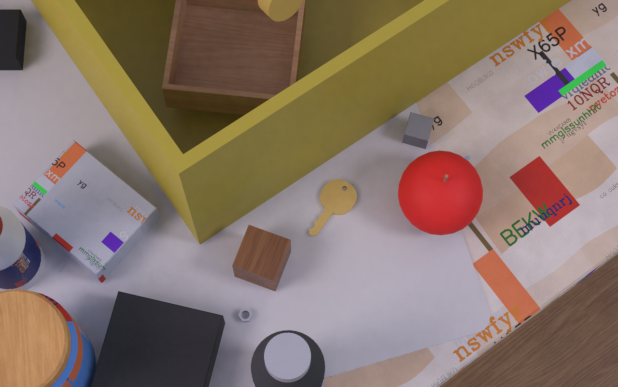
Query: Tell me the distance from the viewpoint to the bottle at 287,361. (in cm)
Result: Estimated at 74.1 centimeters.
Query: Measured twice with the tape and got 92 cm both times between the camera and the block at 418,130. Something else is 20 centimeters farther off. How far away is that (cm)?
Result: It works out to 112 centimeters.
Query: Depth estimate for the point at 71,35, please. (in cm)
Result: 84 centimeters.
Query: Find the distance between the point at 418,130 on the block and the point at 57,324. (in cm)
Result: Straight line: 32.1 centimeters.
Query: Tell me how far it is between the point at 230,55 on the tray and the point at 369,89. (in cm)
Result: 13.9 centimeters
